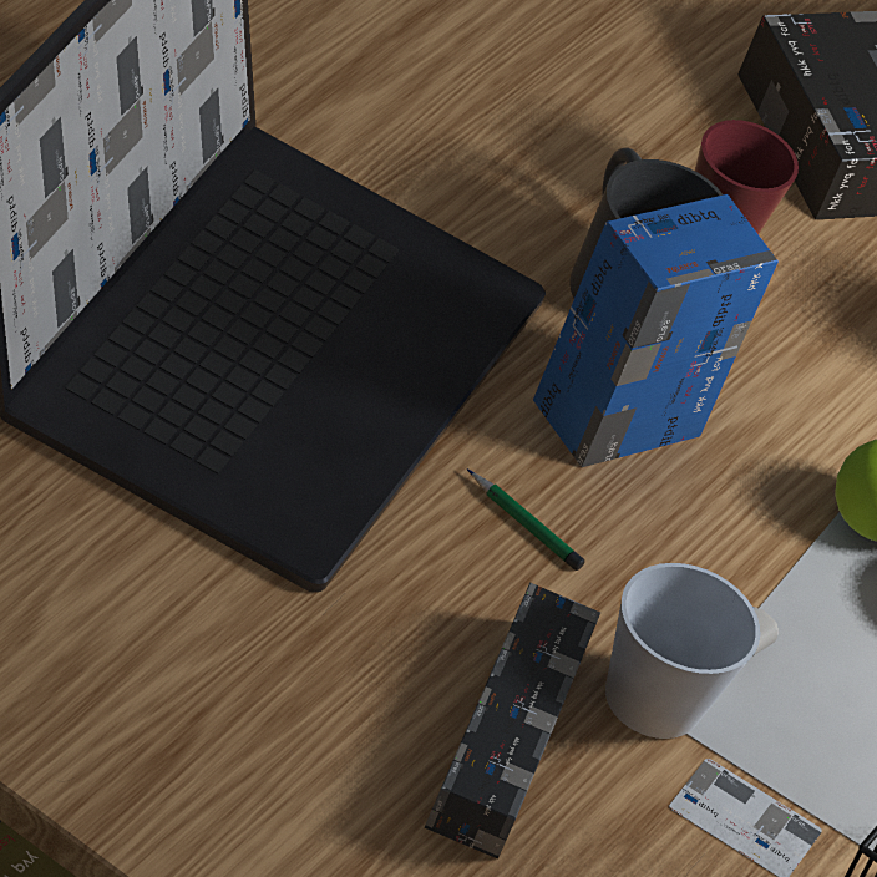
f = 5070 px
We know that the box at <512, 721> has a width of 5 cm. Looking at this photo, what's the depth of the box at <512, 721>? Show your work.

Actual size = 5.0 cm (given)
Endpoints: (477, 705), (549, 736)
Size in the image = sqrt((549 - 477)**2 + (736 - 705)**2) = 78 px
Distance = focal length * actual size / size in the image = 5070 * 5.0 / 78 = 325.0 cm
